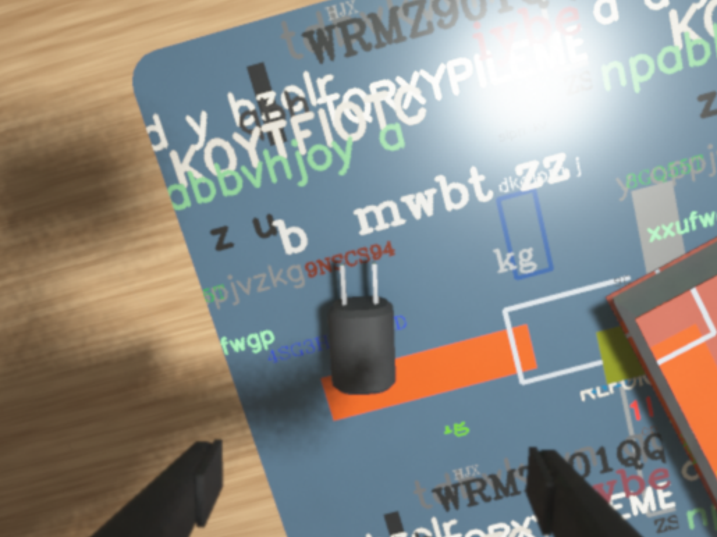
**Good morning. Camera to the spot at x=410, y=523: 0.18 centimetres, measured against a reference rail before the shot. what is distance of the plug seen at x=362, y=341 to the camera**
About 25.3 centimetres.

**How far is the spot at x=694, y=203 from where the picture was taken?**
About 26.4 centimetres.

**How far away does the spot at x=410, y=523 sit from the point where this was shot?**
About 30 centimetres, going by the photo. Is 0.18 centimetres a typo?

